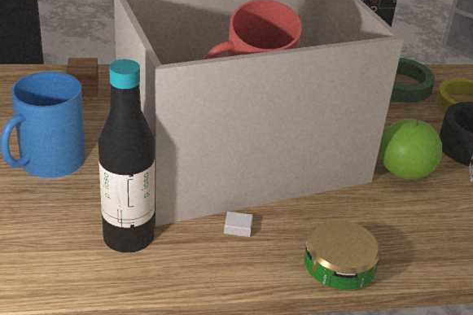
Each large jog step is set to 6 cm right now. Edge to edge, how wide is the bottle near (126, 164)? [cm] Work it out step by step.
Distance: about 76.5 cm
Endpoints: (98, 156), (154, 156)
Apparent size = 154 - 98 = 56 px
Focal length: about 720 px
True size = distance * apparent size / focal length = 76.5 * 56 / 720 = 6.0 cm
